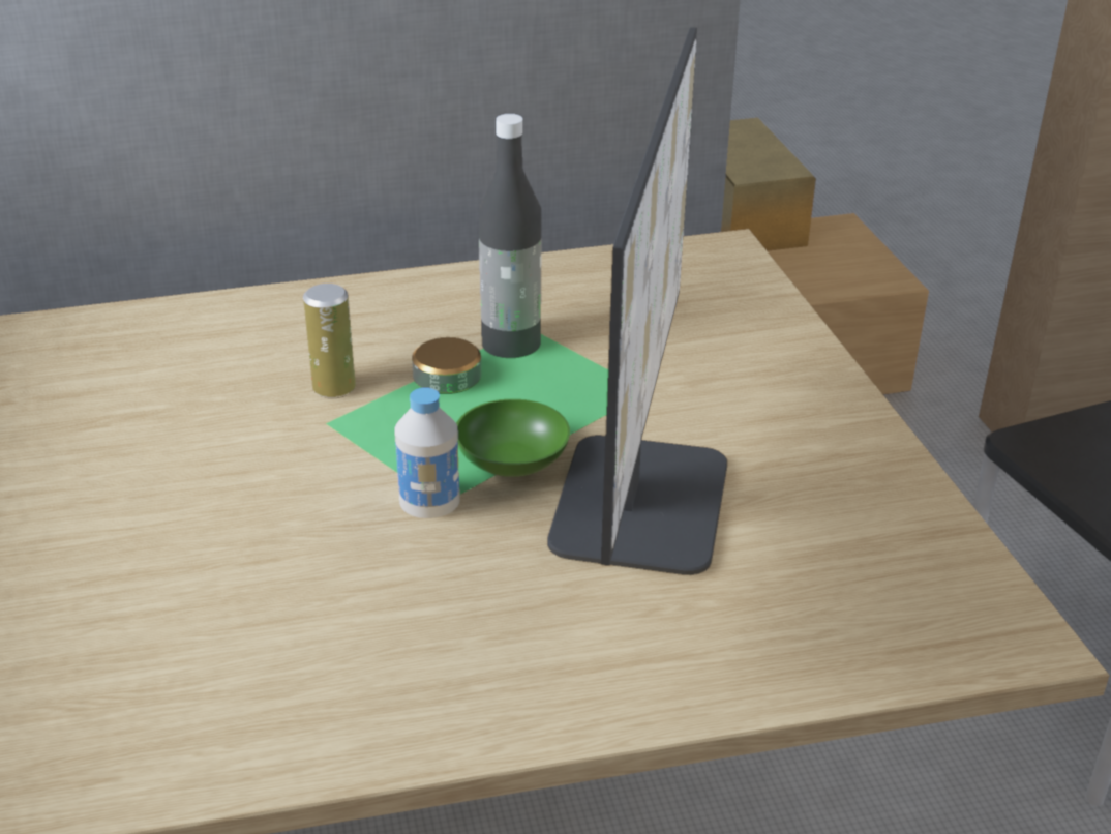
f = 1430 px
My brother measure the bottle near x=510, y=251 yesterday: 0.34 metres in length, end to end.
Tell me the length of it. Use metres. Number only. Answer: 0.34
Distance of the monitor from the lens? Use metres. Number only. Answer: 1.42
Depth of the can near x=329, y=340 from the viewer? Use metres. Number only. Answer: 1.87
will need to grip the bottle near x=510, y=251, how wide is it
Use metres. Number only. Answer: 0.08
